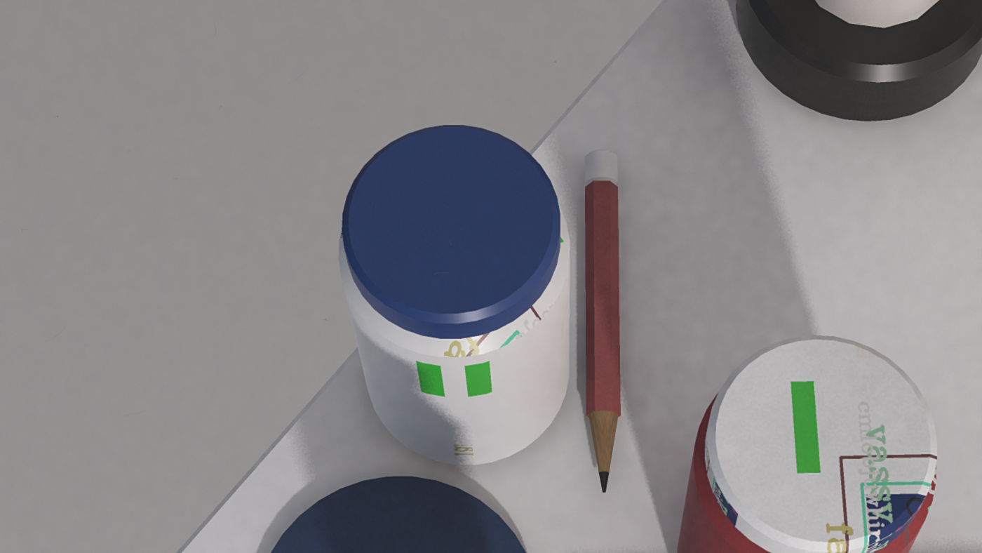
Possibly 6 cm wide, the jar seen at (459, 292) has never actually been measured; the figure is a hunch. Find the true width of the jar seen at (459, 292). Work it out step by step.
Distance ≈ 60.3 cm
Edges: (345, 295), (569, 295)
Size in pixels = 569 − 345 = 224 px
Focal length ≈ 2180 px
Actual size = distance × size in pixels / focal length = 60.3 × 224 / 2180 = 6.2 cm
